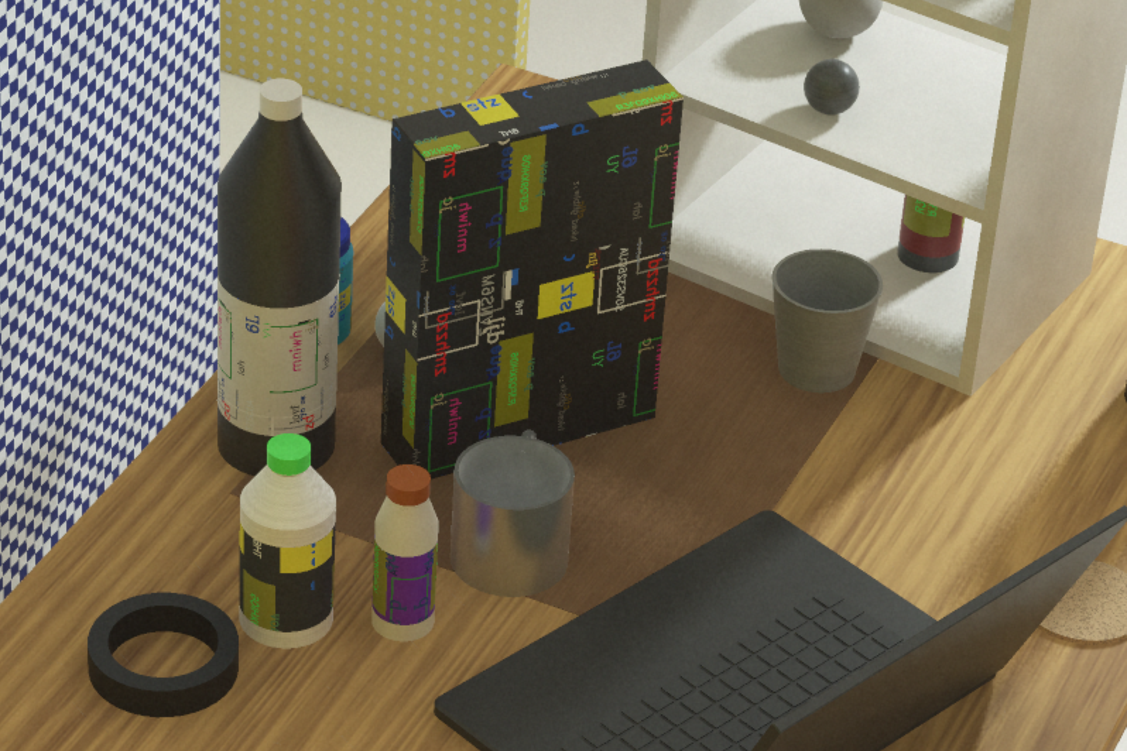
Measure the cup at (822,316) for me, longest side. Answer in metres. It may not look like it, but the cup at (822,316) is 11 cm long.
0.11 meters
